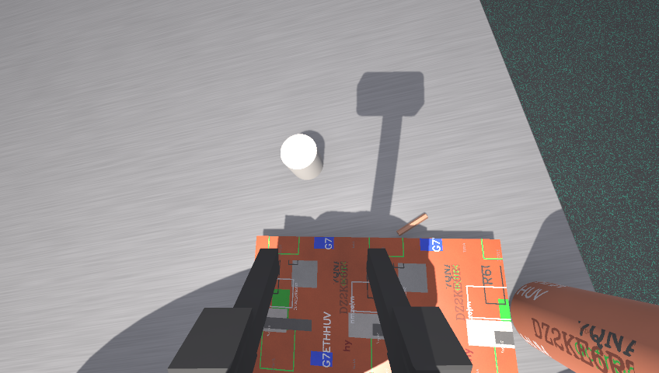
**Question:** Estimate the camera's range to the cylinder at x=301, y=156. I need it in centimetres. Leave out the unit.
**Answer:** 22.2

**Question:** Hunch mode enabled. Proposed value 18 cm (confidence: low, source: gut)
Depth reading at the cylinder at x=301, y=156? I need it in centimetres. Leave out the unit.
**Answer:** 22.2

